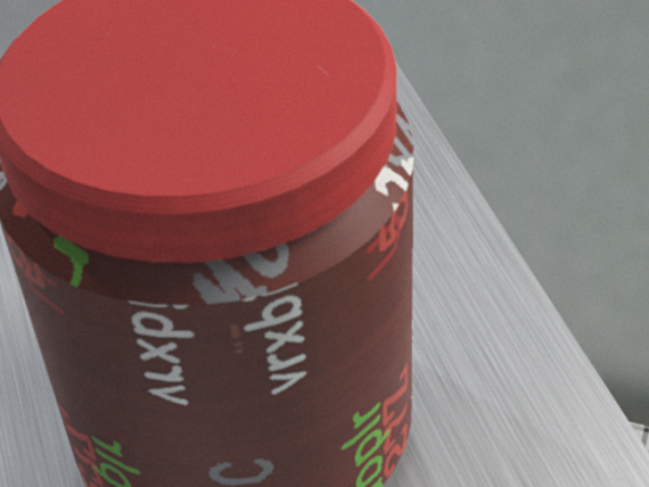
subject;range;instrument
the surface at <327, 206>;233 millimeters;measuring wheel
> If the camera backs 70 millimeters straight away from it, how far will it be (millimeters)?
It works out to 303 millimeters.
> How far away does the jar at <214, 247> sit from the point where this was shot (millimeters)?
Depth: 228 millimeters.
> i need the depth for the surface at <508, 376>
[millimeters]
335 millimeters from the camera.
